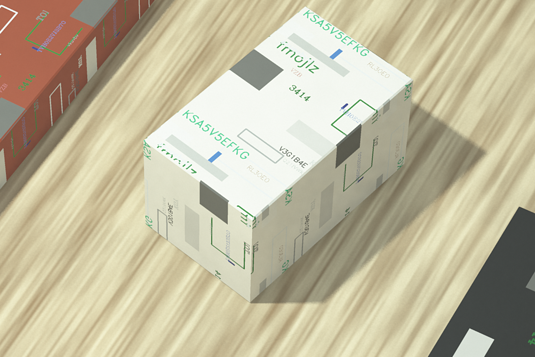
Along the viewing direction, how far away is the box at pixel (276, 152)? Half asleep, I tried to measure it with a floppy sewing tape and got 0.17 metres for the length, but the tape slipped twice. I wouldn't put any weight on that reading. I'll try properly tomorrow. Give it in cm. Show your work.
True span ~ 13.7 cm
Endpoints: (172, 243), (379, 57)
Apparent span = sqrt((379 - 172)**2 + (243 - 57)**2) = 278 px
Focal length ~ 2500 px
Depth = focal length * true span / apparent span = 2500 * 13.7 / 278 = 123.2 cm
